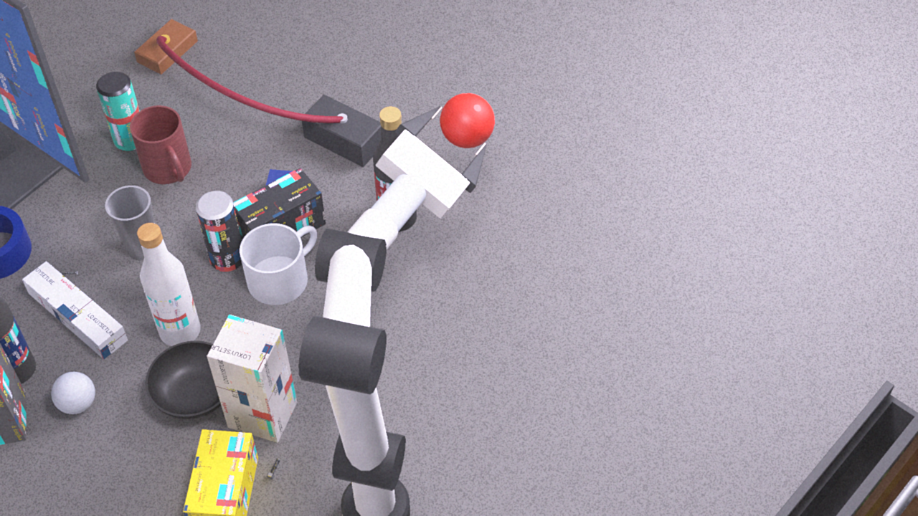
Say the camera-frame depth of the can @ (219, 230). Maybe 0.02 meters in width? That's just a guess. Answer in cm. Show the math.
True size ≈ 5.1 cm
Edge pixels: (203, 235), (238, 227)
Size in the image = √((238 - 203)² + (235 - 227)²) = 36 px
Focal length ≈ 1320 px
Distance from the camera = focal length × true size / size in the image = 1320 × 5.1 / 36 = 187.0 cm
